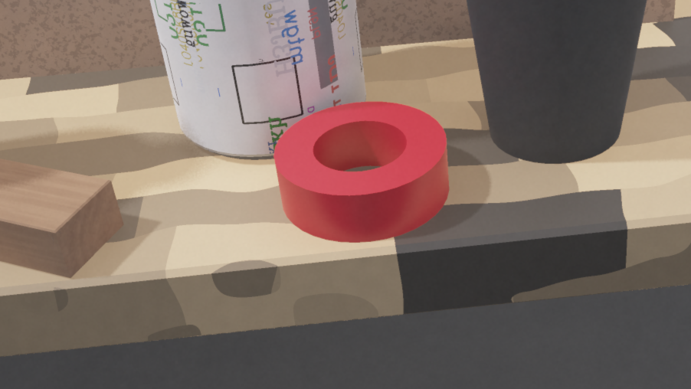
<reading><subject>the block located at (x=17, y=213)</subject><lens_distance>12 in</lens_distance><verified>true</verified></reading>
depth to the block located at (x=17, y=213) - 12 in
